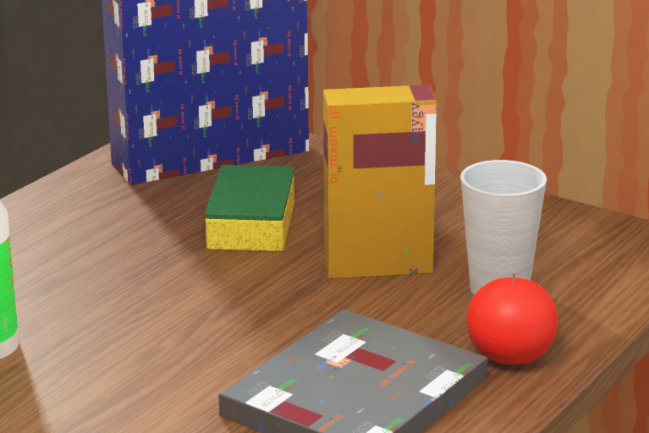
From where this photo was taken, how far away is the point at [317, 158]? ~1.89 m
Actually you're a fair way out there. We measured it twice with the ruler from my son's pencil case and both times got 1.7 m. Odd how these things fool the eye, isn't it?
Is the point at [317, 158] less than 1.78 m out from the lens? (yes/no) yes
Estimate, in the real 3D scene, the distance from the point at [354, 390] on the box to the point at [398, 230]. ~0.22 m
